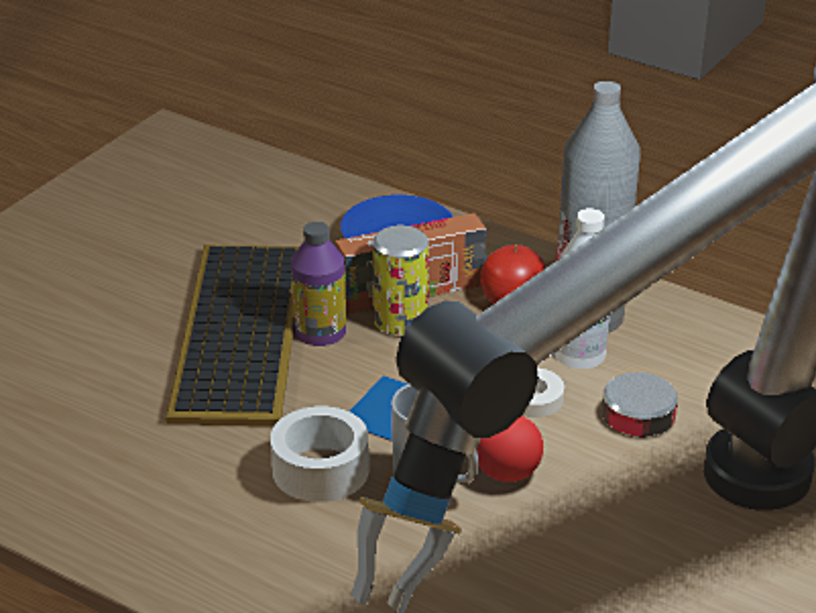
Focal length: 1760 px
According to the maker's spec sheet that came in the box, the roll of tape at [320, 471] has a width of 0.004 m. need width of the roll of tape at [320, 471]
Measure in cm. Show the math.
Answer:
0.004 m can't be right, so I'll go by the picture.
Distance from the camera ≈ 189.2 cm
Opposite edges: (271, 455), (367, 455)
Apparent size = 367 − 271 = 96 px
Real size = distance from the camera × apparent size / focal length = 189.2 × 96 / 1760 = 10.3 cm
